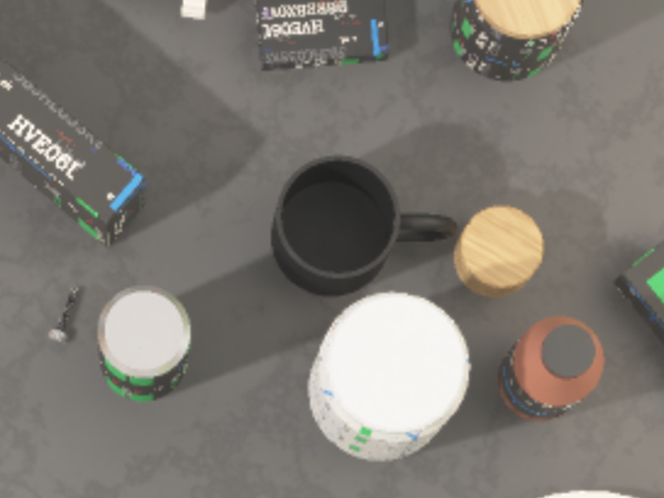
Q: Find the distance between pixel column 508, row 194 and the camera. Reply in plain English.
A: Seen from the camera, pixel column 508, row 194 lies at a depth of 6.9 feet.
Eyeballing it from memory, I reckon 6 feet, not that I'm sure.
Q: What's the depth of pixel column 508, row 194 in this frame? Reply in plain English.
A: The range from the camera to pixel column 508, row 194 is 6.9 feet.
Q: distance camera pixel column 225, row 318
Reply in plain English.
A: Relative to the camera, pixel column 225, row 318 sits at a depth of 6.9 feet.
